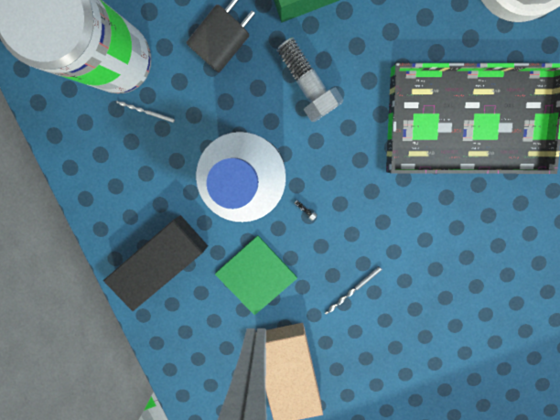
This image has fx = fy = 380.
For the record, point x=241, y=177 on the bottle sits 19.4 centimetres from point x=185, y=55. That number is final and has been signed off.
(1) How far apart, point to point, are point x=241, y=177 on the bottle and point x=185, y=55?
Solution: Straight line: 19.4 centimetres.
